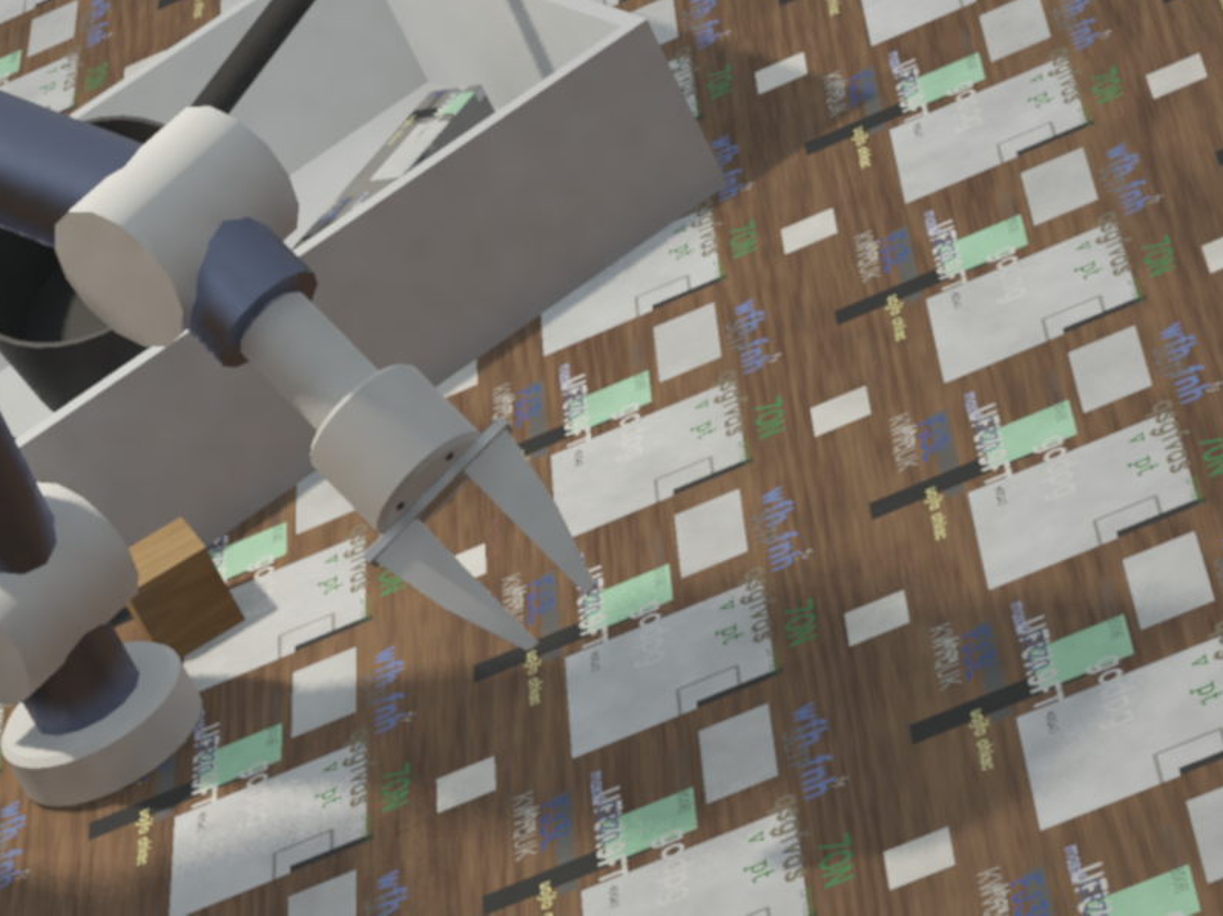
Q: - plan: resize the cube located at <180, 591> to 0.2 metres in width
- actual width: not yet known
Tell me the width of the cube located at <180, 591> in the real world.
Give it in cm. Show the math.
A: Depth ≈ 304.7 cm
Edge pixels: (132, 616), (215, 567)
Size in the image = √((215 - 132)² + (616 - 567)²) = 96 px
Focal length ≈ 5410 px
Real size = depth · size in the image / focal length = 304.7 · 96 / 5410 = 5.4 cm
